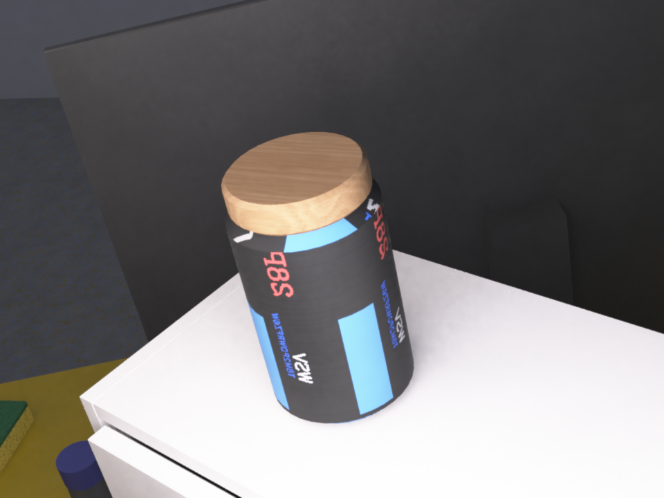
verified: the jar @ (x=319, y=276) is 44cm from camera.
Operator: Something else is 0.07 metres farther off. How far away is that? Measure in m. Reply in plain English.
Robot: Going by the figure you gave, it's 0.51 metres.
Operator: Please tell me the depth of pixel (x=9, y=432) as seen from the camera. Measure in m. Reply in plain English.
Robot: Depth: 1.084 metres.
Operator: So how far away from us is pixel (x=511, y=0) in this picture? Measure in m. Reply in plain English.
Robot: That's 0.697 metres.
